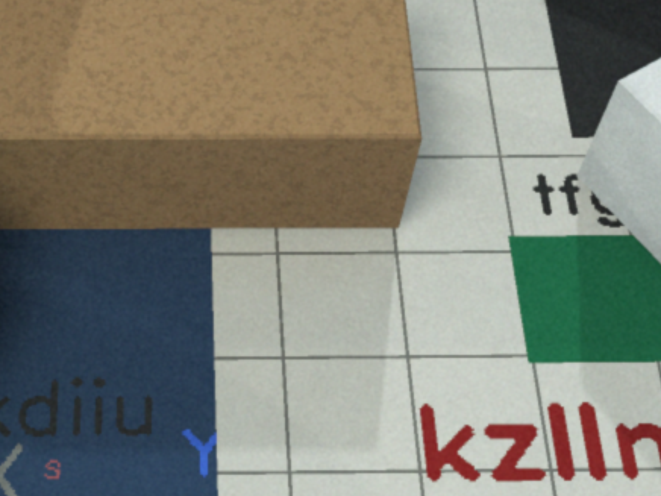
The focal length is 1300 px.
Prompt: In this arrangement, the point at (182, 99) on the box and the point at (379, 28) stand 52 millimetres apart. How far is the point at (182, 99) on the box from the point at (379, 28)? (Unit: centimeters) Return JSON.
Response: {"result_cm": 5.2}

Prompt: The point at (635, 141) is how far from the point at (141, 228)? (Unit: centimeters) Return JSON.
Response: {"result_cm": 12}

